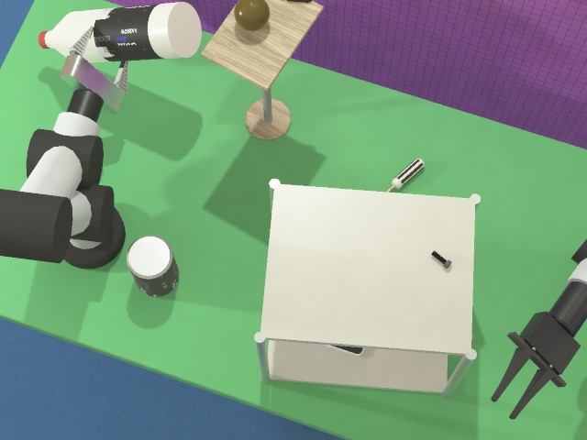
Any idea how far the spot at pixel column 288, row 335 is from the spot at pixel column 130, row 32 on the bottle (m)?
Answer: roughly 0.57m
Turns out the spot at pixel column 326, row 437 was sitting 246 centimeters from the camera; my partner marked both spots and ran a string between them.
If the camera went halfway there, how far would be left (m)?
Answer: That would be 1.23m.
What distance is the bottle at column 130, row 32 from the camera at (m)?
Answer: The camera is 1.73m from the bottle at column 130, row 32.
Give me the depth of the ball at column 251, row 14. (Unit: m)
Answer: The camera is 1.58m from the ball at column 251, row 14.
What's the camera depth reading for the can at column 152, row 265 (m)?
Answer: The depth is 1.72m.
